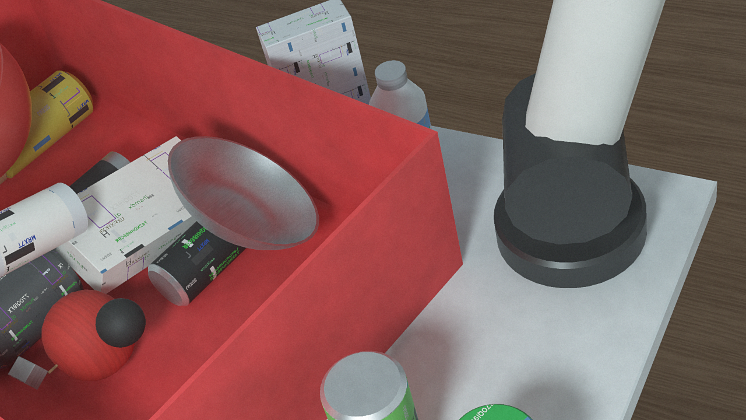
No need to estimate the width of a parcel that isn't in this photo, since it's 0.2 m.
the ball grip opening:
0.04 m
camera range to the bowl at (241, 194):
1.08 m
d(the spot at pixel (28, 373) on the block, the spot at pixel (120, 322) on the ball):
0.1 m
